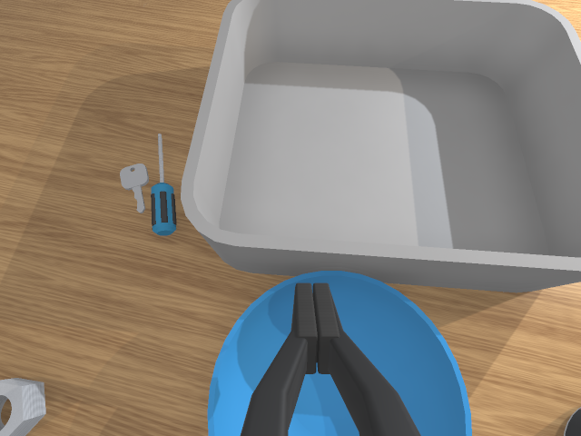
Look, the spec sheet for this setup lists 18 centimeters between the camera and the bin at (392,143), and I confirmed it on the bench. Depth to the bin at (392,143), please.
18 centimeters
